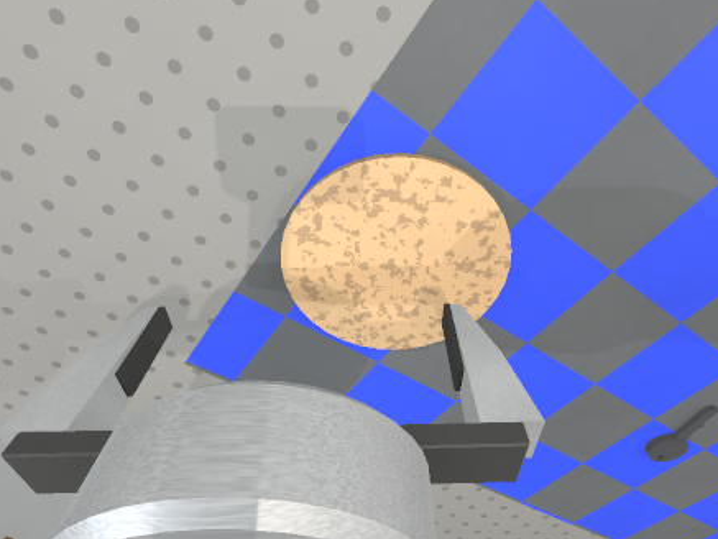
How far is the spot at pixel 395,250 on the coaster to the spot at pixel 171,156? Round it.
My estimate is 9 cm.

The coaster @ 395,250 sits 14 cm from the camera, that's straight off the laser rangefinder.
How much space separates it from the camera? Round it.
14 cm, as you mentioned.

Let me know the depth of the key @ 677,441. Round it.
That's 20 cm.

